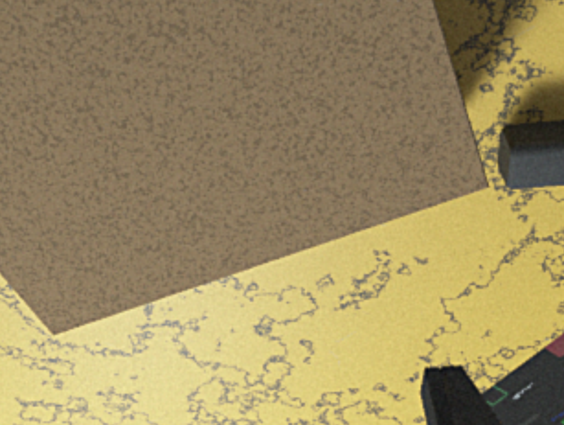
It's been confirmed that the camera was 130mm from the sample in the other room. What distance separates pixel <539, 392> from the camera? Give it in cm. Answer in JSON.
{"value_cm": 145.5}
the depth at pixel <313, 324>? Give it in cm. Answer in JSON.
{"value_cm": 50.5}
